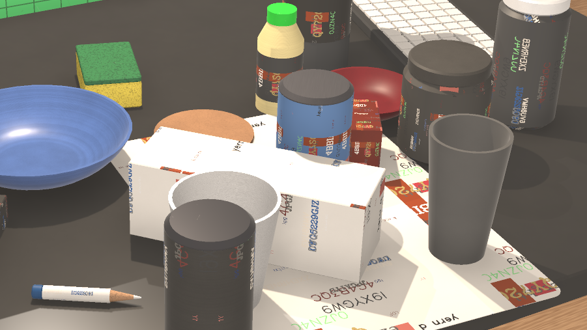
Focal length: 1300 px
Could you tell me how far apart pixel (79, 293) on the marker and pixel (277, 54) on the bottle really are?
About 37.8 centimeters.
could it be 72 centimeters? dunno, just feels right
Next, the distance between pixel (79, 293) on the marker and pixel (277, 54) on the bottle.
About 37.8 centimeters.
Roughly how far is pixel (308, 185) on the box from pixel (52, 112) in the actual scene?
About 33.4 centimeters.
